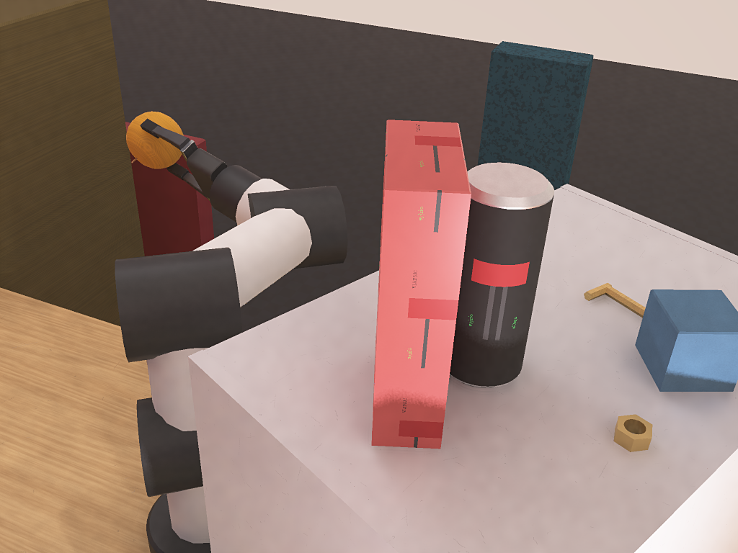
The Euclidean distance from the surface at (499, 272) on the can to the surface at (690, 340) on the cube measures 131 millimeters.
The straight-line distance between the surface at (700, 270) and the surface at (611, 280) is 79 millimeters.
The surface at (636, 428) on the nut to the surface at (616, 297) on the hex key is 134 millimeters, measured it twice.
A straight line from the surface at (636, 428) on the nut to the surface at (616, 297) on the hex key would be 134 millimeters long.
